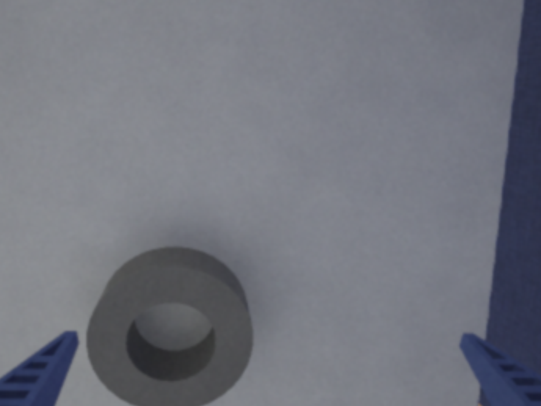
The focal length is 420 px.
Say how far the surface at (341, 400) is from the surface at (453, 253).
Approximately 0.081 meters.
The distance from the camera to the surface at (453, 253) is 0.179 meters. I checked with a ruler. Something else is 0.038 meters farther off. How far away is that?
0.217 meters.
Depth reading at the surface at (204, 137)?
Approximately 0.15 meters.
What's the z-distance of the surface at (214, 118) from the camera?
Approximately 0.149 meters.
